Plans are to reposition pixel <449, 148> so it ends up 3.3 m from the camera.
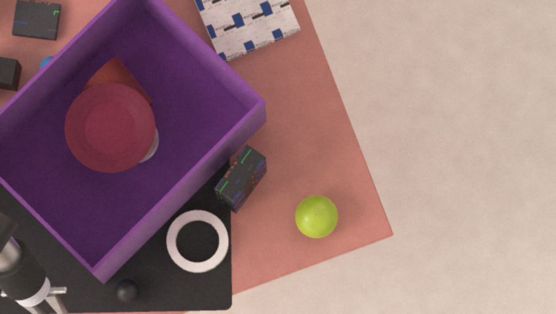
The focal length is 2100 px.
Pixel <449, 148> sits 4.4 m from the camera.
